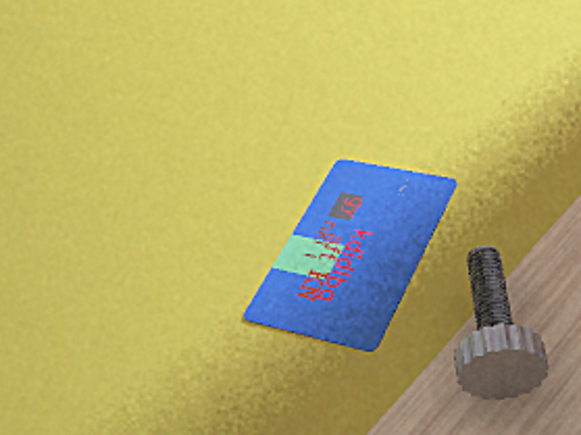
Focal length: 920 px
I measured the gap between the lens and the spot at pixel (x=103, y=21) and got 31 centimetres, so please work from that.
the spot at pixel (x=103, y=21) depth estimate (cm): 31
